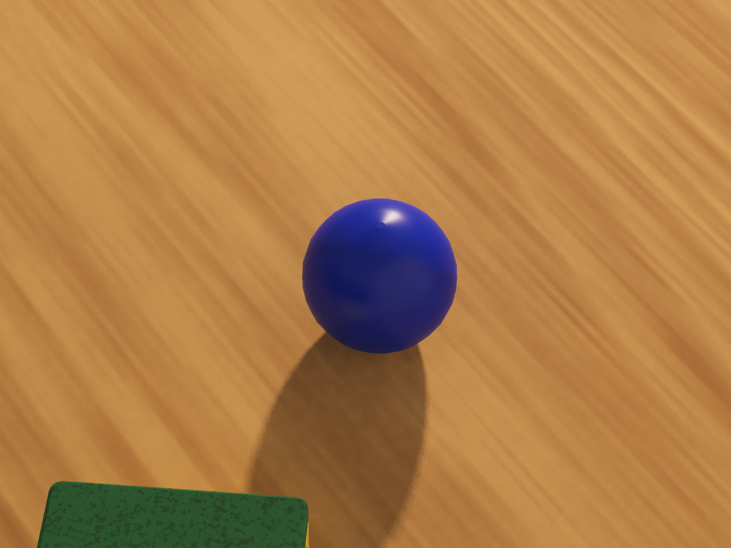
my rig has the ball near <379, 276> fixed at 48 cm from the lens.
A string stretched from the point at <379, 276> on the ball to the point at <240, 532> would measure 8.1 cm.
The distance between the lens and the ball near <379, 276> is 48 cm.
